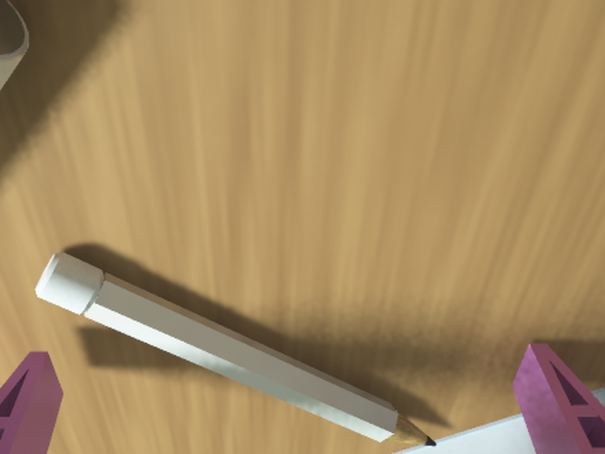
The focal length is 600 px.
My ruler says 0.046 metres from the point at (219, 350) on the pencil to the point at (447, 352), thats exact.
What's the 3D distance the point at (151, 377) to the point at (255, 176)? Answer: 0.059 metres
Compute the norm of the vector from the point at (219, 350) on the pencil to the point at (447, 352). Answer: 0.046 metres
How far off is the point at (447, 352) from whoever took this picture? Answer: 0.121 metres
